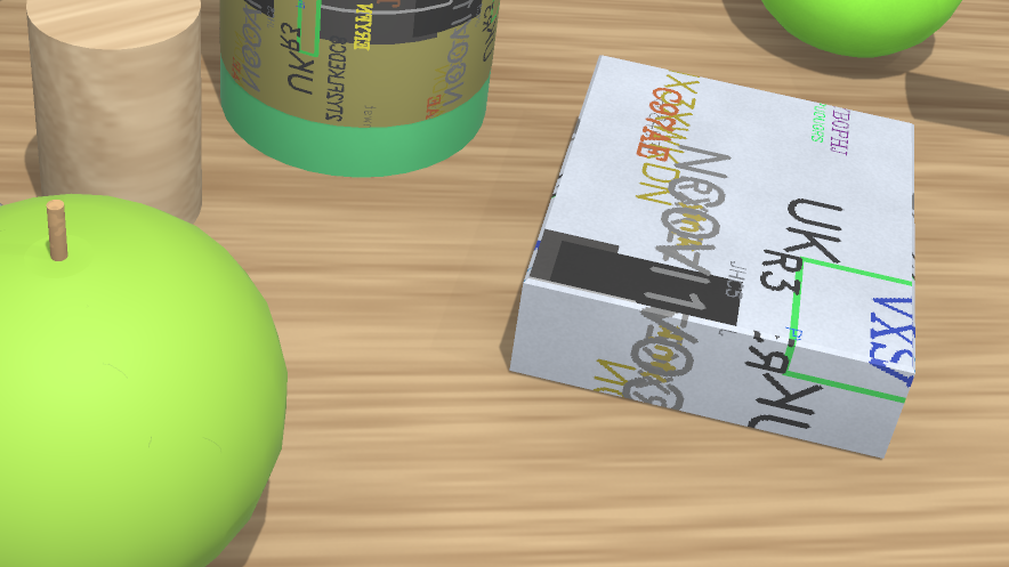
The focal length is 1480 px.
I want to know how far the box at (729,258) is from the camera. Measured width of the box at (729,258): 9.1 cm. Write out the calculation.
Real size ≈ 9.1 cm (as stated)
Endpoints: (547, 208), (914, 295)
Apparent size = sqrt((914 - 547)^2 + (295 - 208)^2) = 377 px
Depth = focal length * real size / apparent size = 1480 * 9.1 / 377 = 35.7 cm
